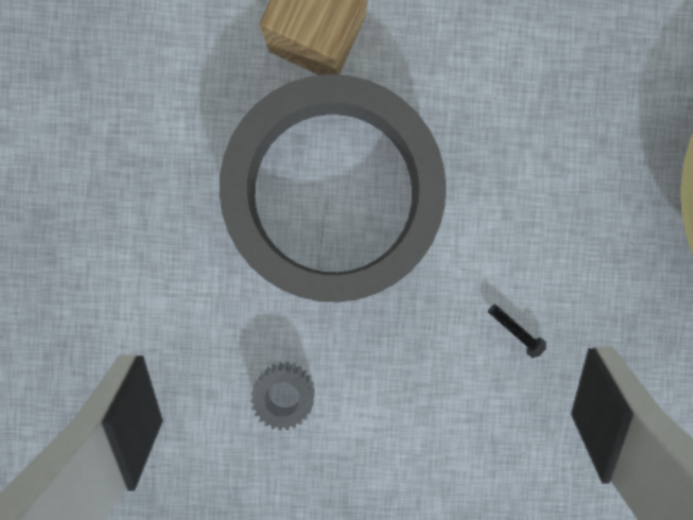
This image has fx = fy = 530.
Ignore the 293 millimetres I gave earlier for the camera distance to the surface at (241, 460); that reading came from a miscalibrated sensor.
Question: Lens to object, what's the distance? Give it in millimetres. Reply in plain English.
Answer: The z-distance from the camera to the surface at (241, 460) is 262 millimetres.

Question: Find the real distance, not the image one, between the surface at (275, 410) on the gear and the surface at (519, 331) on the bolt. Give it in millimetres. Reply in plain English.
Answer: The straight-line distance between the surface at (275, 410) on the gear and the surface at (519, 331) on the bolt is 123 millimetres.

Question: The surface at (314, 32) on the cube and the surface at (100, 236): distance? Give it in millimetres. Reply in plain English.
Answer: As the crow flies, the surface at (314, 32) on the cube to the surface at (100, 236) is 138 millimetres.

